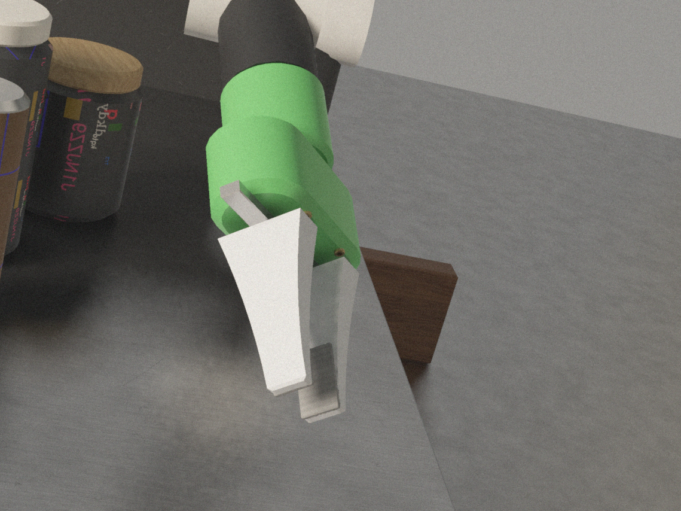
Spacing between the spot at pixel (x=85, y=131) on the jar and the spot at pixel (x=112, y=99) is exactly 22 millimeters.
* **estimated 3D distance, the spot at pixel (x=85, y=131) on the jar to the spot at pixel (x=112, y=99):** 22 millimeters
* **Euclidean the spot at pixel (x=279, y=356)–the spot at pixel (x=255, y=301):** 22 millimeters
